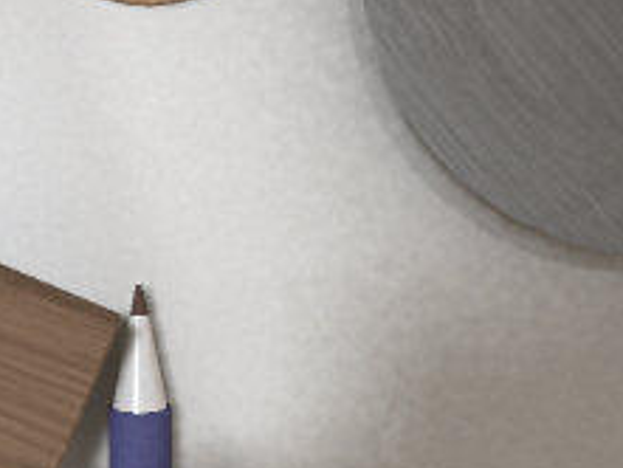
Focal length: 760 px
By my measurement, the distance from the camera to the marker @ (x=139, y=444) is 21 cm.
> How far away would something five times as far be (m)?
1.05
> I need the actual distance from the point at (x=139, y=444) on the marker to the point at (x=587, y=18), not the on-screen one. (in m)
0.185
